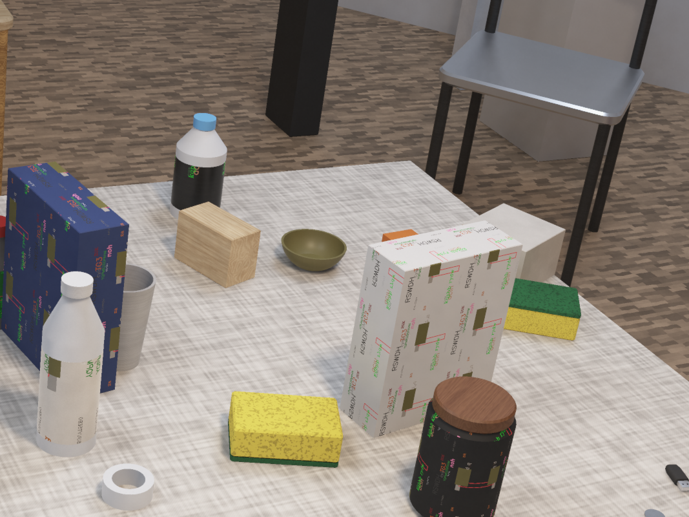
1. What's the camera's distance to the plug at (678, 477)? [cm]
Around 150cm.
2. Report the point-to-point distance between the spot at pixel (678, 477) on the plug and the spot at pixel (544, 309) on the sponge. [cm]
Just about 31cm.
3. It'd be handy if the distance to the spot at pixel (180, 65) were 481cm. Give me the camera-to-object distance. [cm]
Close to 439cm.
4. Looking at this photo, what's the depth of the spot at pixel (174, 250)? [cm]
Maybe 181cm.
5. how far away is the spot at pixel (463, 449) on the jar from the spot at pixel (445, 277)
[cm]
About 20cm apart.
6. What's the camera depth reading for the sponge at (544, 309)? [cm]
About 173cm from the camera.
